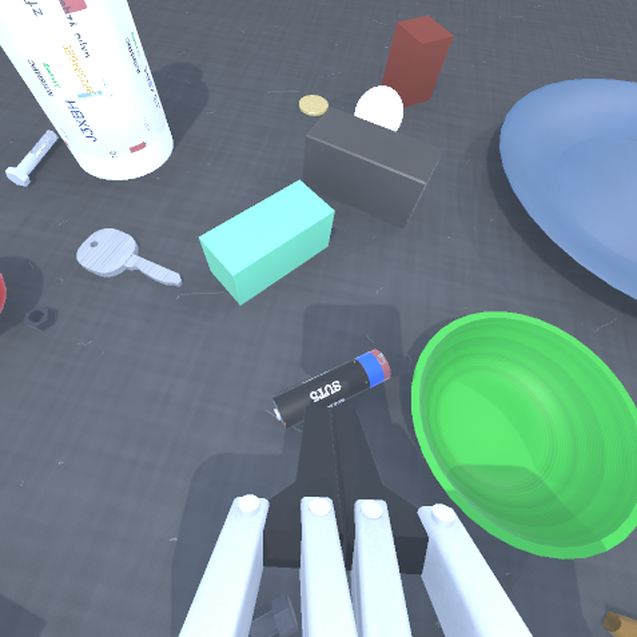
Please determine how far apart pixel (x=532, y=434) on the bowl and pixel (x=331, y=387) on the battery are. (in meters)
I get 0.088 m.
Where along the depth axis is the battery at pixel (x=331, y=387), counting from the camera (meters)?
Maybe 0.131 m.
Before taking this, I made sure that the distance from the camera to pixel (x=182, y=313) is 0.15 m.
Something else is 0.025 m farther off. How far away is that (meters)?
That would be 0.175 m.
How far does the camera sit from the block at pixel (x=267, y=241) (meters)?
Depth: 0.141 m.
